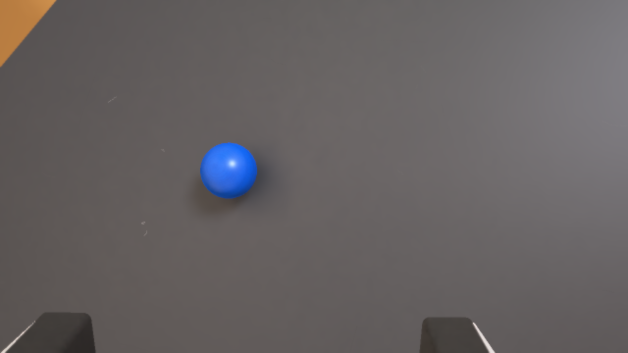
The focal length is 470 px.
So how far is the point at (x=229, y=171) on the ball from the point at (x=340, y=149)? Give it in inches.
2 in
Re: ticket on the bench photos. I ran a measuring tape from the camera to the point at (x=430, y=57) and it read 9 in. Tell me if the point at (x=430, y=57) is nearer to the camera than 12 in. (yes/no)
yes
